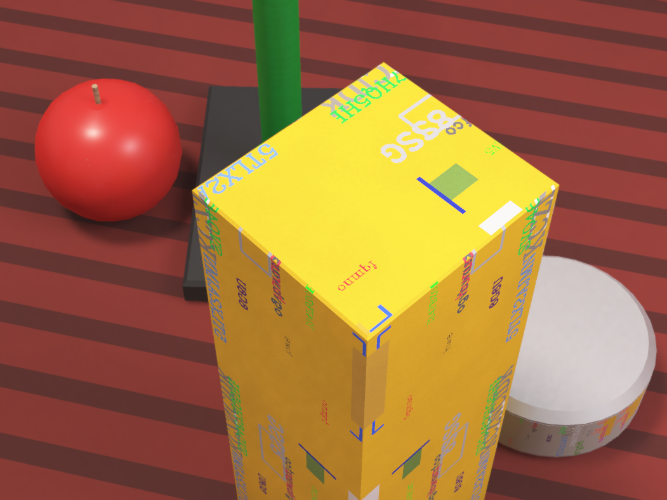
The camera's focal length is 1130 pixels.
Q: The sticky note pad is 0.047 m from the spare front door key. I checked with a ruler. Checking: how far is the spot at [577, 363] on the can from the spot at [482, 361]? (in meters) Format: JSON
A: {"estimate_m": 0.124}
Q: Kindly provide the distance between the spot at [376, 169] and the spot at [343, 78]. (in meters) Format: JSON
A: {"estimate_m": 0.314}
